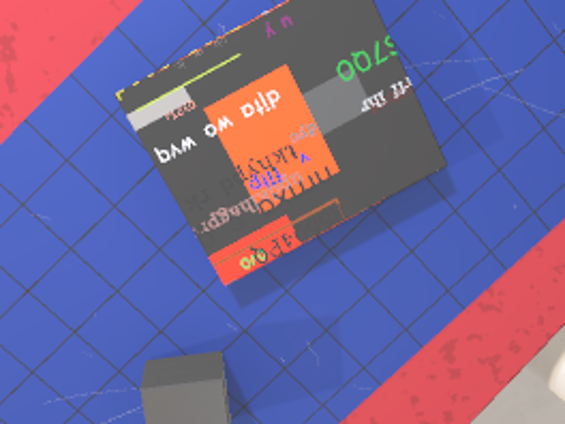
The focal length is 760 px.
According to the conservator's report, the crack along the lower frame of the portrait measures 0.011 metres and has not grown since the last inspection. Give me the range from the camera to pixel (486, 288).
Roughly 0.409 metres.
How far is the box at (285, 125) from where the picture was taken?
Estimated at 0.361 metres.
